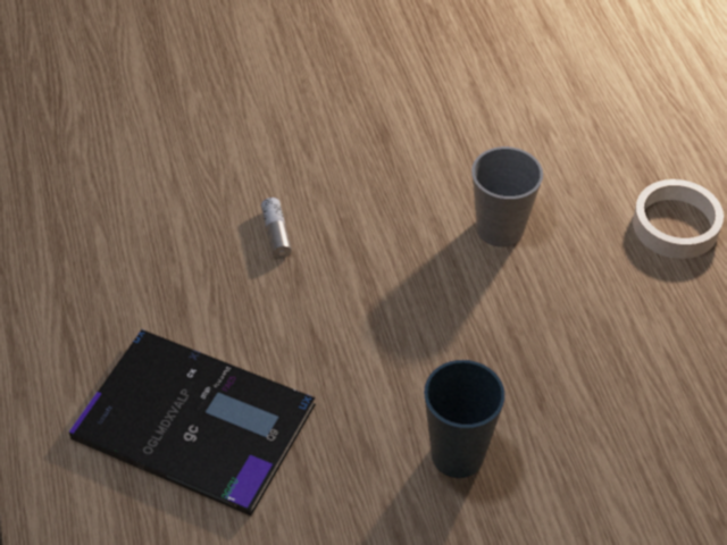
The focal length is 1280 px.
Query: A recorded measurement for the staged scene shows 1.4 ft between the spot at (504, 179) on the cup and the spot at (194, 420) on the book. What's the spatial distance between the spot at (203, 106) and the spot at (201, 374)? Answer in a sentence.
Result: It comes to 1.3 ft.
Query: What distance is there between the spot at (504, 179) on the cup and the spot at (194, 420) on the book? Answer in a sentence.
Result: It's 1.4 ft.
